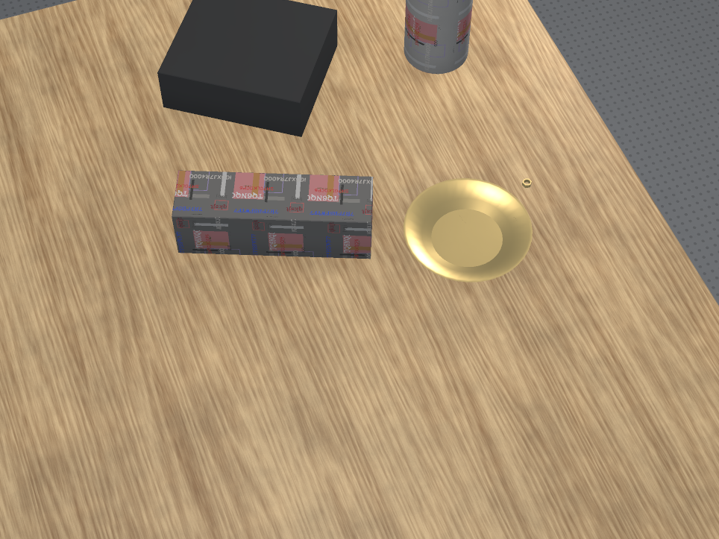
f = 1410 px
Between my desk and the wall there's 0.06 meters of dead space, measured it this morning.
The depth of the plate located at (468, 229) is 1.57 meters.
